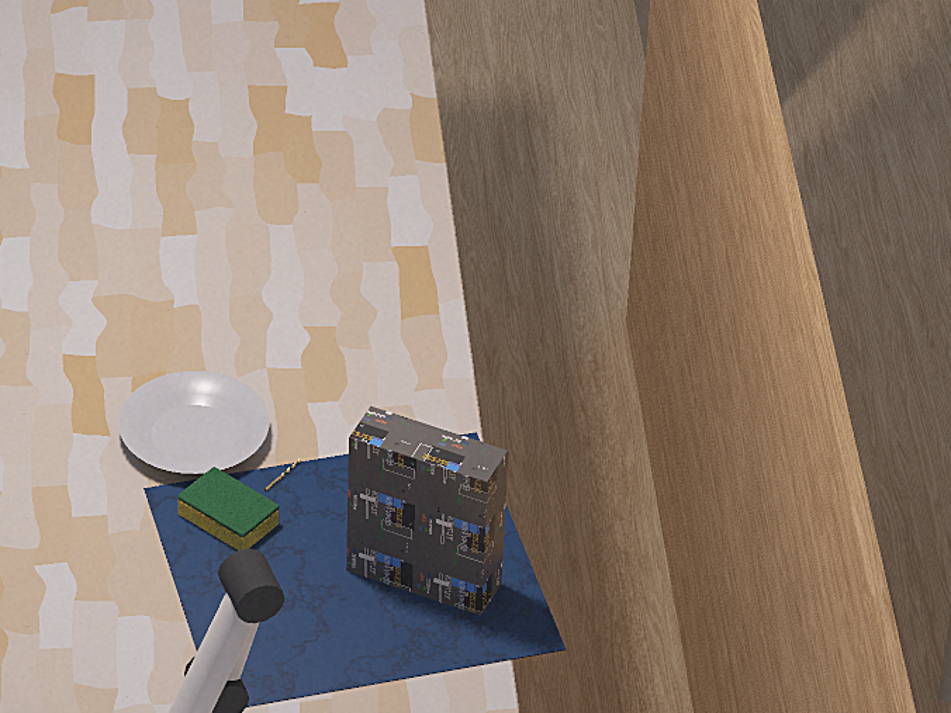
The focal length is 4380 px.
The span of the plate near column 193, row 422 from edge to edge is 0.18 m.
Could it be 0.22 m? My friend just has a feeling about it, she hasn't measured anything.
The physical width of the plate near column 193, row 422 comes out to 0.18 m.
